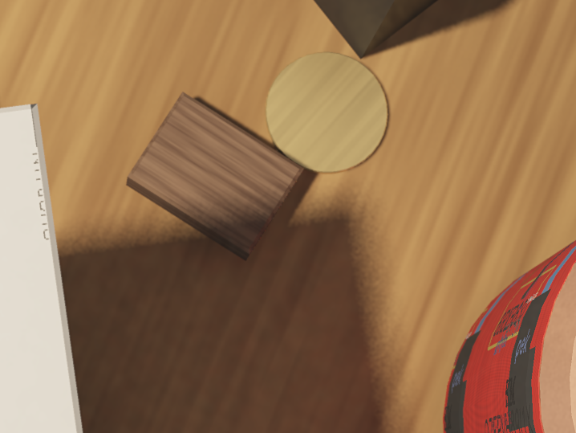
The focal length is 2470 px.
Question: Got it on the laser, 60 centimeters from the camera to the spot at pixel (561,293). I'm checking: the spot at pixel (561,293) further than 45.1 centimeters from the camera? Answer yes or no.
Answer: Yes

